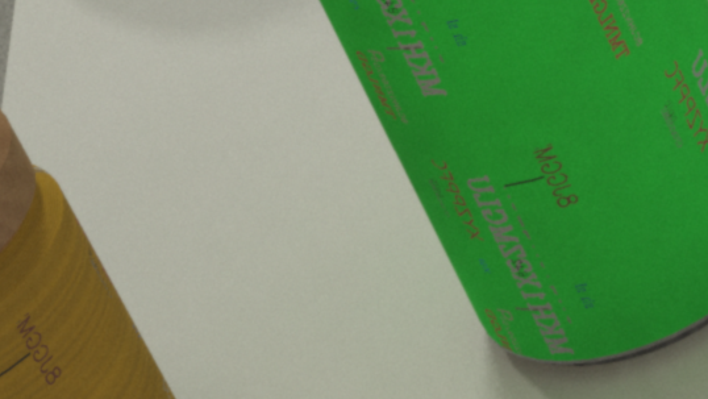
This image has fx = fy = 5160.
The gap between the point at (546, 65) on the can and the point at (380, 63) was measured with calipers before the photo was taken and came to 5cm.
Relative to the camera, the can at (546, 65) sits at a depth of 147cm.
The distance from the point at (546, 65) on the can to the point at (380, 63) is 5cm.
